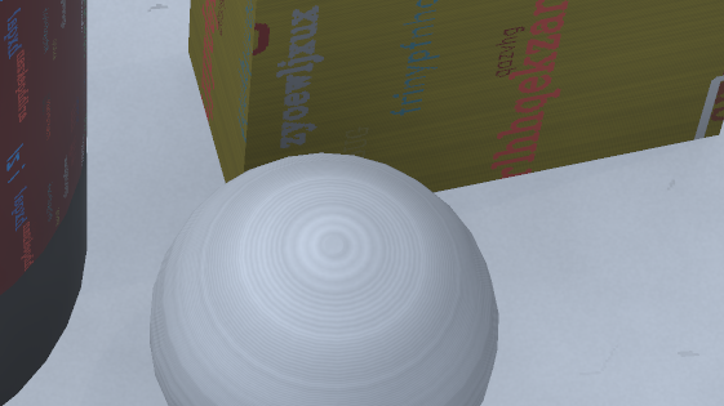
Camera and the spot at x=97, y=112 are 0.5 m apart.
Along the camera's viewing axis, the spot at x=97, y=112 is 0.5 m out.
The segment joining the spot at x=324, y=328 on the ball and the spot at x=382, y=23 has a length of 0.041 m.
